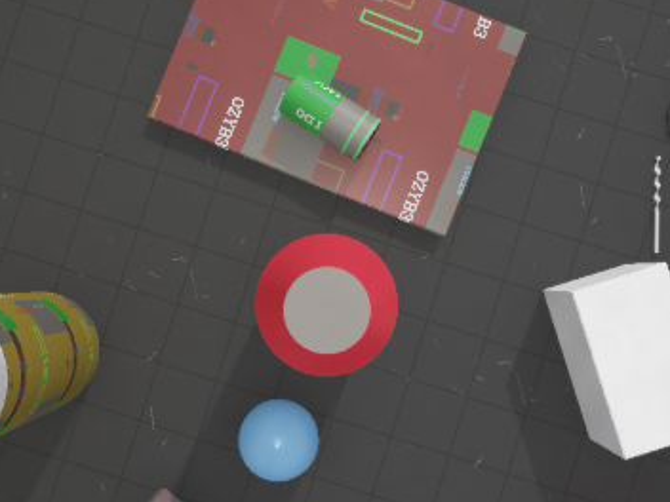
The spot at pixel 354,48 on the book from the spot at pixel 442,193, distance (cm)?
~9.5 centimetres
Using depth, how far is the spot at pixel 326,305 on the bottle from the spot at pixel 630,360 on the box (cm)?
~19 centimetres
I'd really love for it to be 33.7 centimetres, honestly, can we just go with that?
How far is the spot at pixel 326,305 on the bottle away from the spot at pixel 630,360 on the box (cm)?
~19 centimetres
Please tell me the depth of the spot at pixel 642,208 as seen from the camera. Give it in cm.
~40 centimetres
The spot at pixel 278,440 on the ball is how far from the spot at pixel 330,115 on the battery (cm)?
~16.9 centimetres
